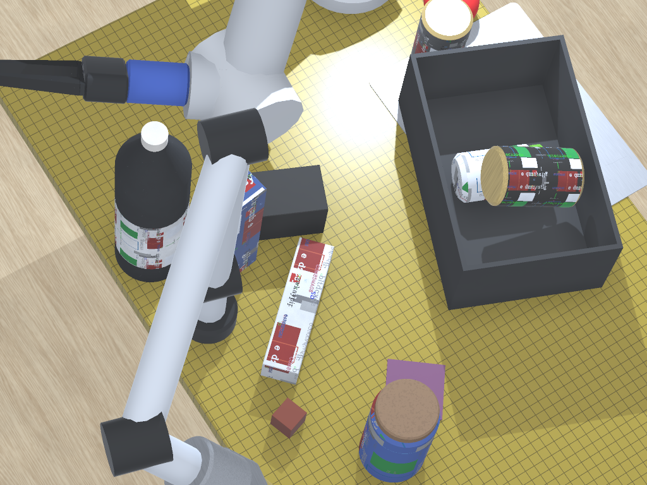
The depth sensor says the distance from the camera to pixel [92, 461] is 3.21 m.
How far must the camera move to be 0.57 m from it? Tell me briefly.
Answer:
That would be 2.64 m.
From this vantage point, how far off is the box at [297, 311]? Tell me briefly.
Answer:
That's 2.48 m.
